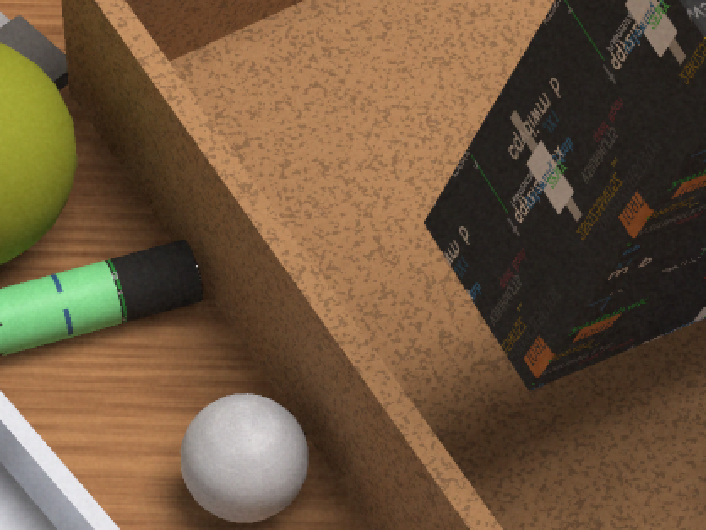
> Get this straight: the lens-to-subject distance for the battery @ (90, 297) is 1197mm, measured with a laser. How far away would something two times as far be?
It works out to 2394mm.
